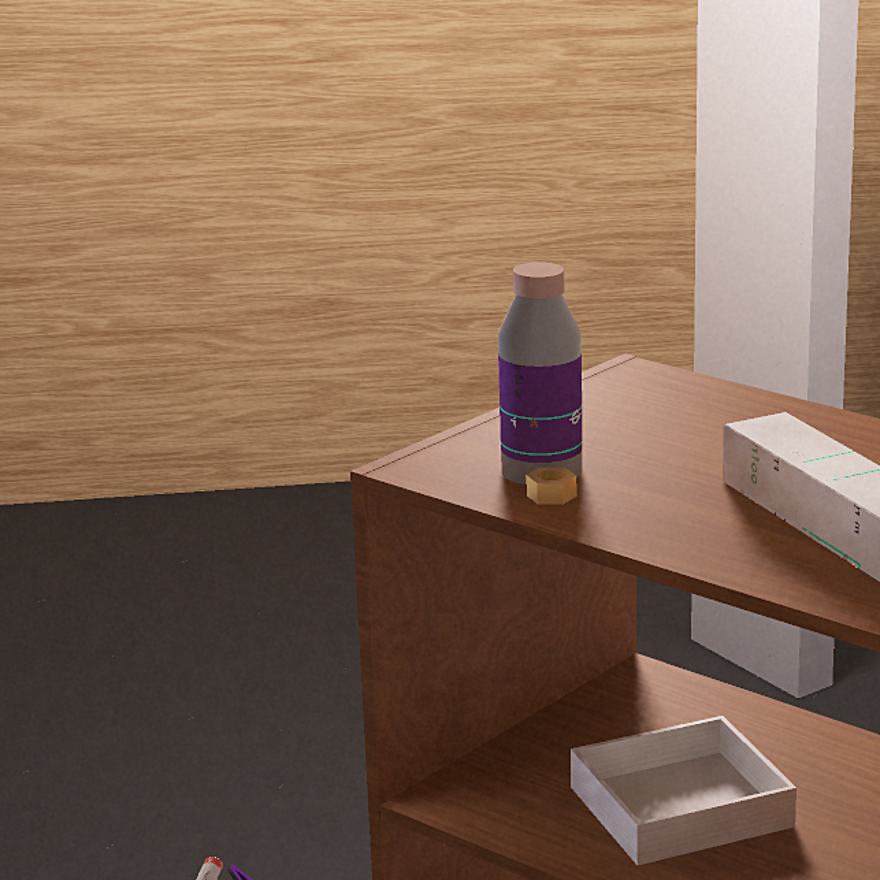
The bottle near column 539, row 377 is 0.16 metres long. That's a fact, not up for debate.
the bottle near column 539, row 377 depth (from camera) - 1.78 metres
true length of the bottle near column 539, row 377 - 0.16 metres
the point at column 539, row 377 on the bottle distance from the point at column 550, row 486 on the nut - 0.09 metres
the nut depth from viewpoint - 1.78 metres
